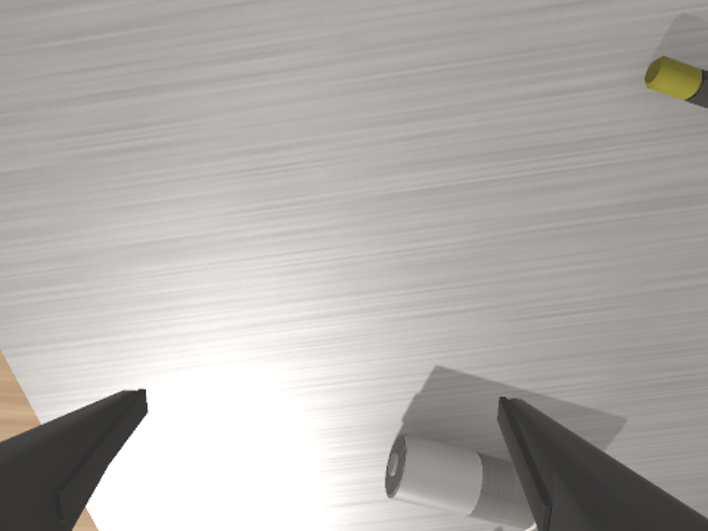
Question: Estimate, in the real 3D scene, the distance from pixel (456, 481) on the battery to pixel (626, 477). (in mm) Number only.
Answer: 110

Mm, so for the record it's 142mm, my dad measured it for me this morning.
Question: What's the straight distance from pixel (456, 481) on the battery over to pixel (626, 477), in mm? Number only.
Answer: 142

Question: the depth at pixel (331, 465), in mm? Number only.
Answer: 256

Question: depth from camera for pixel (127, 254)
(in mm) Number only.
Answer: 208

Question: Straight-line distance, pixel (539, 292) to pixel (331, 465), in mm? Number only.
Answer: 124

